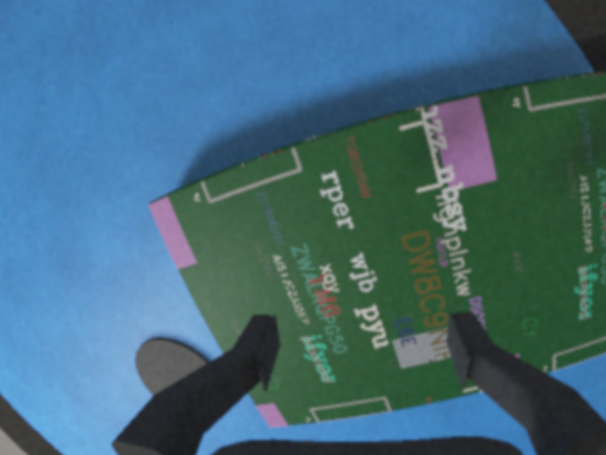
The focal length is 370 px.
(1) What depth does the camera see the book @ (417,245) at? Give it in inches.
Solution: 6.6 in
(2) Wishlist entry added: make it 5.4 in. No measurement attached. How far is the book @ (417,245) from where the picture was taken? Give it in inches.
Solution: 6.6 in
